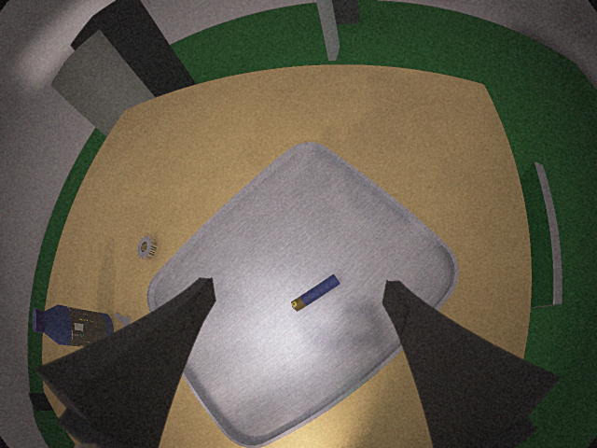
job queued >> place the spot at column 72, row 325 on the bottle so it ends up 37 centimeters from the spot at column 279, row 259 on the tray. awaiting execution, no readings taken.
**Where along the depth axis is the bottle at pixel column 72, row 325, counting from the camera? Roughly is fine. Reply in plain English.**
I'd estimate 16 centimeters.

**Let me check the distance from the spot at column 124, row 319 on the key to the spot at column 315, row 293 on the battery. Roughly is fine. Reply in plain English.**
Somewhere around 26 centimeters.

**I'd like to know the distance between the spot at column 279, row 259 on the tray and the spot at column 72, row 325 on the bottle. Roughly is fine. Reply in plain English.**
I'd say 29 centimeters.

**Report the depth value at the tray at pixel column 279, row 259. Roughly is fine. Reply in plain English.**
Looks like 21 centimeters.

